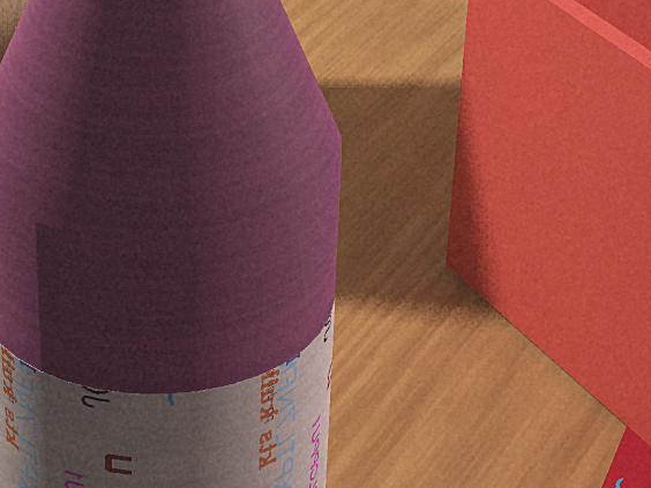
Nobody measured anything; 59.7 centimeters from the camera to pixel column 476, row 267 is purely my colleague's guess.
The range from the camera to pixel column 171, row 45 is 38.3 centimeters.
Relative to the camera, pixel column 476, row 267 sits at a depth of 70.2 centimeters.
